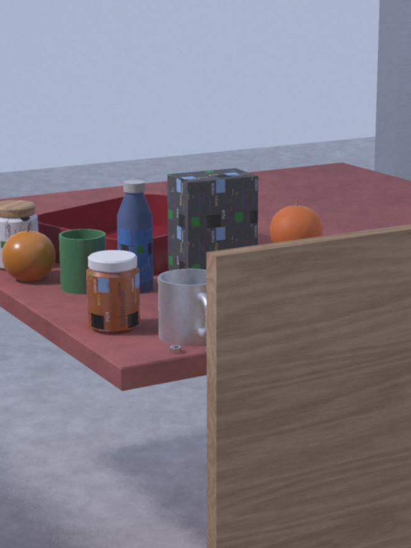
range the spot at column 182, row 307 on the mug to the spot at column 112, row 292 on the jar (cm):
10
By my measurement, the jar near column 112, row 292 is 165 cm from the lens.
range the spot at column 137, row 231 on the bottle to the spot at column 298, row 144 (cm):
556
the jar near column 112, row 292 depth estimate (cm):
165
